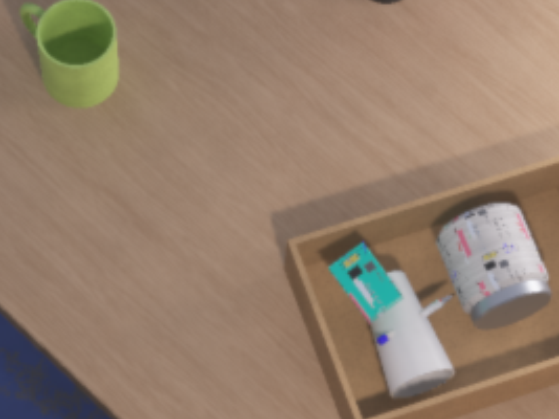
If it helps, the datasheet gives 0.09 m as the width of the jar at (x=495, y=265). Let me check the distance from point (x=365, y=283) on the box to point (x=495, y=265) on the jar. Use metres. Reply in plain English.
Straight line: 0.13 m.
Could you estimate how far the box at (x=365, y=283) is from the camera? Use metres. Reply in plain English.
That's 2.02 m.
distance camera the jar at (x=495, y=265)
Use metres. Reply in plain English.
It's 2.03 m away.
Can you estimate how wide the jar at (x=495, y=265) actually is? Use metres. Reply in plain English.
It's 0.09 m.
